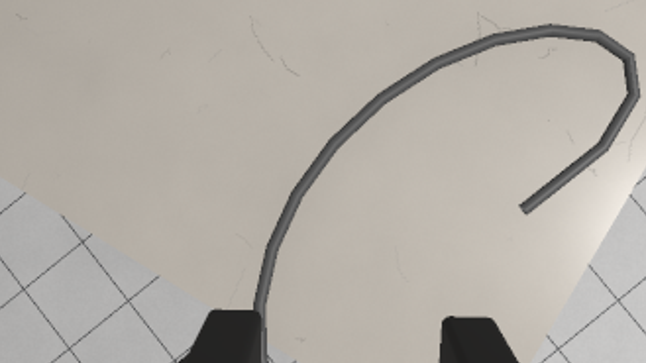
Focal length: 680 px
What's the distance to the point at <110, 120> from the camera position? It's roughly 20.7 centimetres from the lens.
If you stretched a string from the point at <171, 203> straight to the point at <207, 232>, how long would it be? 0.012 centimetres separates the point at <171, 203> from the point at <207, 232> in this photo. About 1.4 centimetres, going by the photo. Is 0.012 centimetres a typo?
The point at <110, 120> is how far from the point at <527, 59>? Roughly 12.6 centimetres.
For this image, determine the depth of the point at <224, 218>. It's roughly 20.3 centimetres from the lens.
